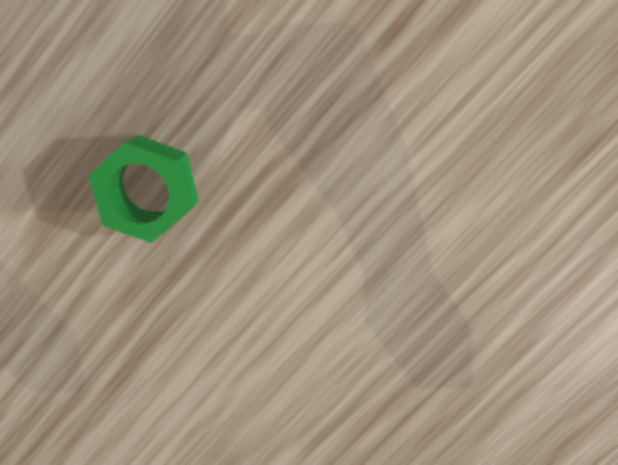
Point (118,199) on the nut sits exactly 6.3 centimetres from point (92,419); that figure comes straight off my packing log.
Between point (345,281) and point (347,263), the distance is 0.5 centimetres.
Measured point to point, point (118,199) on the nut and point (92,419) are 6.3 centimetres apart.
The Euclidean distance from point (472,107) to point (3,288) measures 12.3 centimetres.
